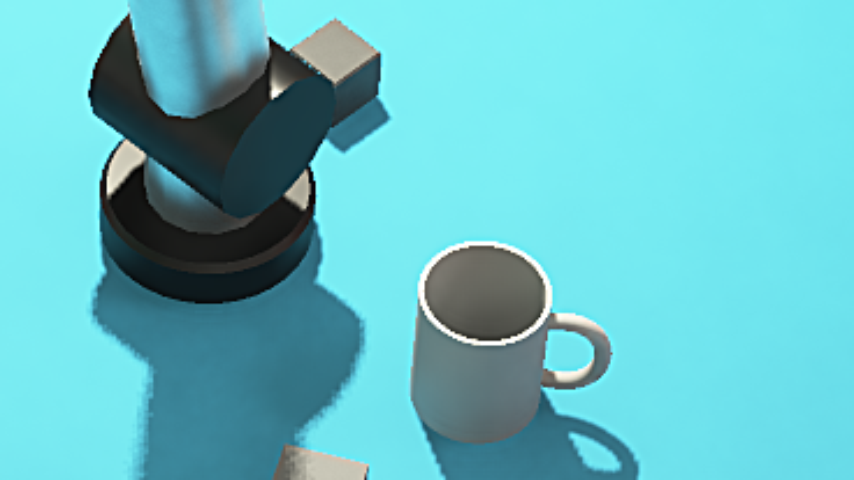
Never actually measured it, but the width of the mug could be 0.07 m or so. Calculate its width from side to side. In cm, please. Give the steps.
Depth ≈ 271.9 cm
Opposite edges: (418, 412), (548, 286)
Size in the image = √((548 − 418)² + (412 − 286)²) = 181 px
Focal length ≈ 4880 px
True size = depth × size in the image / focal length = 271.9 × 181 / 4880 = 10.1 cm
